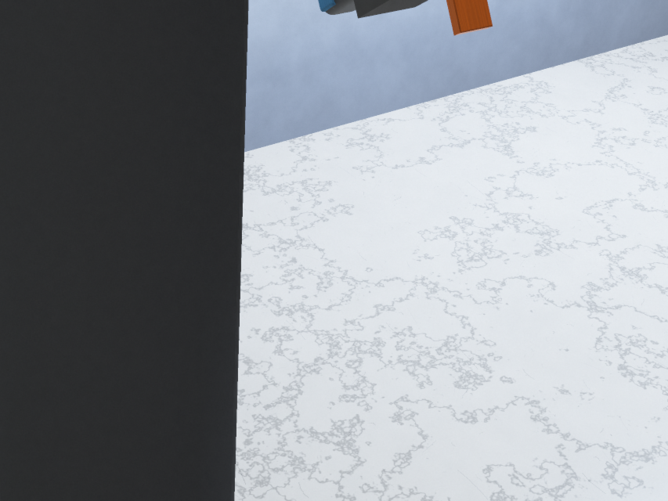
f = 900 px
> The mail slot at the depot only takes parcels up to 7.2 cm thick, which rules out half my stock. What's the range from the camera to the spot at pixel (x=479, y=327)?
Approx. 66.8 cm
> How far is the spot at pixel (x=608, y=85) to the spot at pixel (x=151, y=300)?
Approx. 101.6 cm
